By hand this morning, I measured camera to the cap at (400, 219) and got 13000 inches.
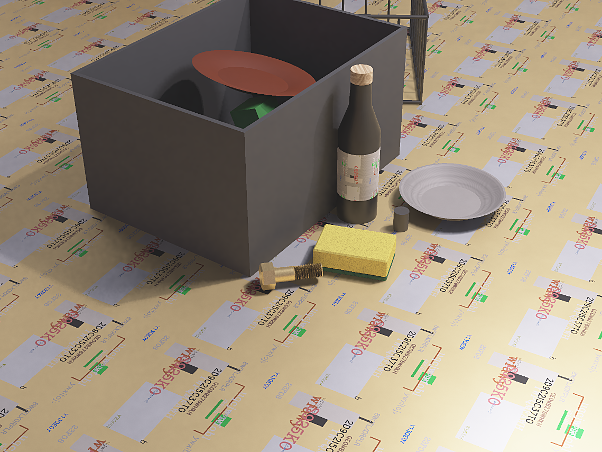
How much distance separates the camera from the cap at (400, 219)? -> 13000 inches can't be right. It looks like about 54 inches.
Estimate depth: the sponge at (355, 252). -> 50.7 inches
